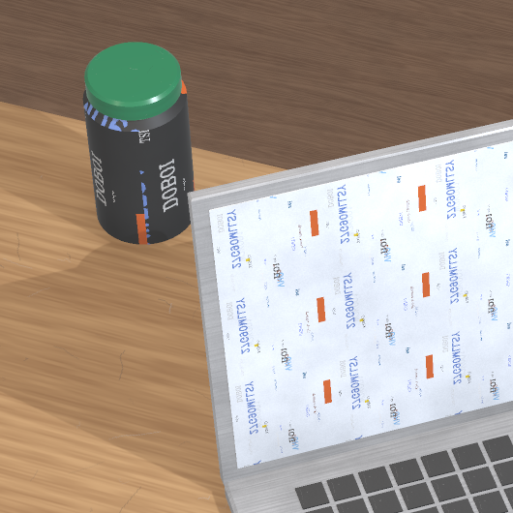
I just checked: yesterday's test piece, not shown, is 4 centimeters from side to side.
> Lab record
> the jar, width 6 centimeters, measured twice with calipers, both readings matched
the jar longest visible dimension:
13 centimeters.
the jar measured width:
6 centimeters.
